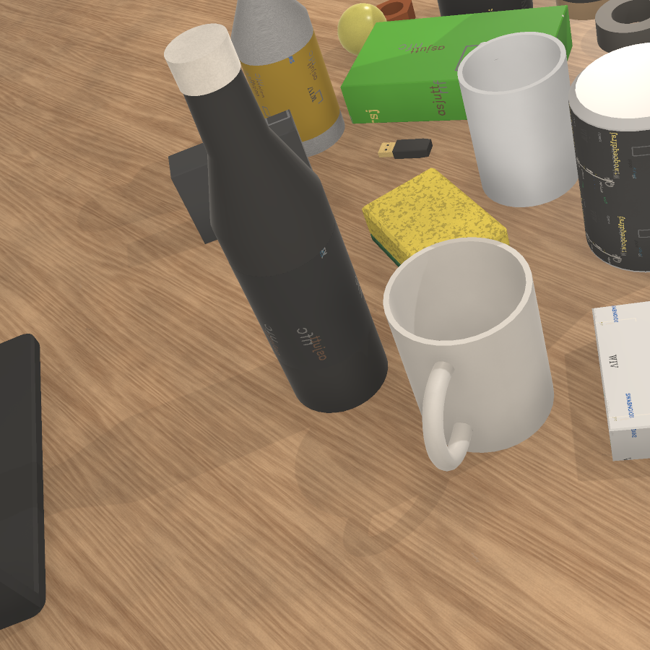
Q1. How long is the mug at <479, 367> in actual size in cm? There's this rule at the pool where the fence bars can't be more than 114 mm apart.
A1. roughly 11.3 cm

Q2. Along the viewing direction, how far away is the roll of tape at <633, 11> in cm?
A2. roughly 69.9 cm

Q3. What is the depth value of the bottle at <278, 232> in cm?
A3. roughly 44.6 cm

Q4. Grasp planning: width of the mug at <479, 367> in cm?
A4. roughly 7 cm

